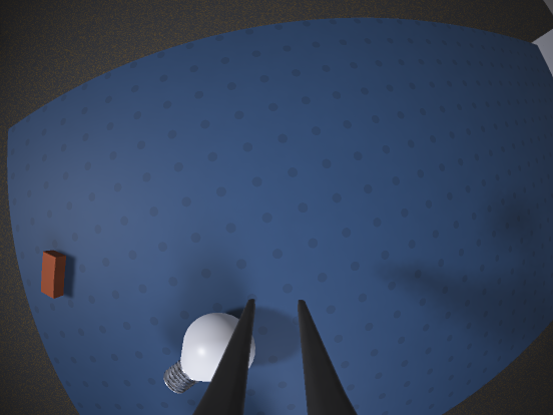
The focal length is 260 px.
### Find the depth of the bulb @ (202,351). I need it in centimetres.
Depth: 16.6 cm.

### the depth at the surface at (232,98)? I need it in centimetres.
Around 23.6 cm.

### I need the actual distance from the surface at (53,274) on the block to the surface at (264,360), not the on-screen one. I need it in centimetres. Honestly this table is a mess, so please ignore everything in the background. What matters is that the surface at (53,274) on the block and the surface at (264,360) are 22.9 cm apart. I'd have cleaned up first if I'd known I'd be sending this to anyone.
22.9 cm

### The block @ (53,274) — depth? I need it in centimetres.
19.3 cm from the camera.

